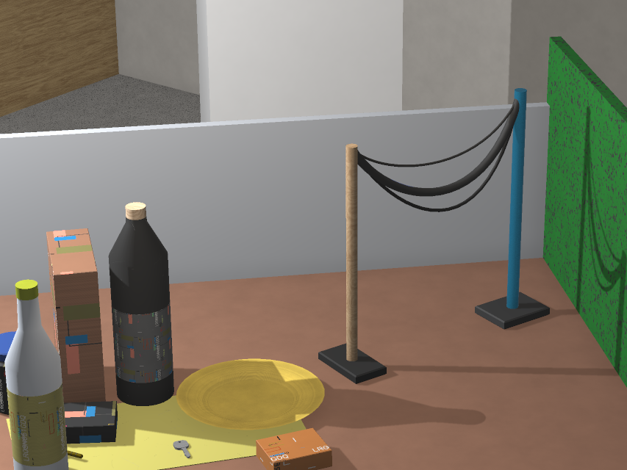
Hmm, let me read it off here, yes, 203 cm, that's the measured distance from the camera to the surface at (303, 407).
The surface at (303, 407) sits 203 cm from the camera.
